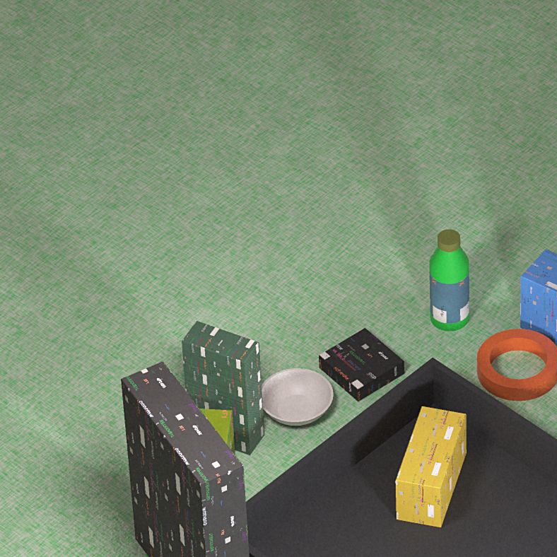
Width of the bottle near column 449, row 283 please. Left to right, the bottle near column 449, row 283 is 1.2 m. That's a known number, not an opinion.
It looks closer to 0.05 m, so I'd double-check that 1.2 m.
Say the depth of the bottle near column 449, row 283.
5.46 m
